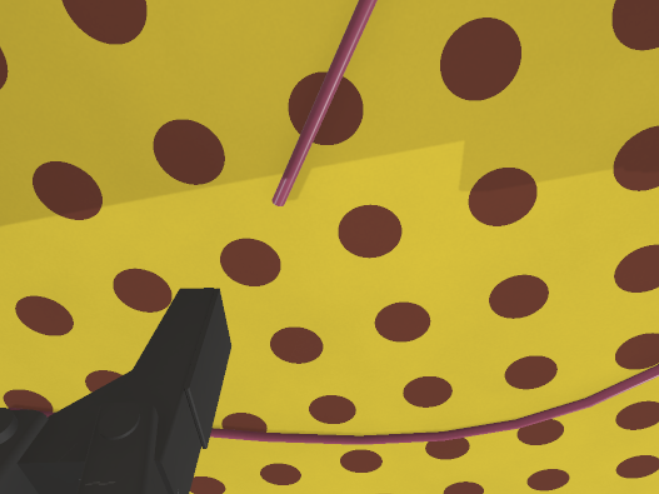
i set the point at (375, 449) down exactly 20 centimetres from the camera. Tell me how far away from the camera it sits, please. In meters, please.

0.2 m

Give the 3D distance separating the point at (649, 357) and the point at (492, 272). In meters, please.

Approximately 0.07 m

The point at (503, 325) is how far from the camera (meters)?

Approximately 0.156 m

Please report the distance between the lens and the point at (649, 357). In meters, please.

Approximately 0.161 m

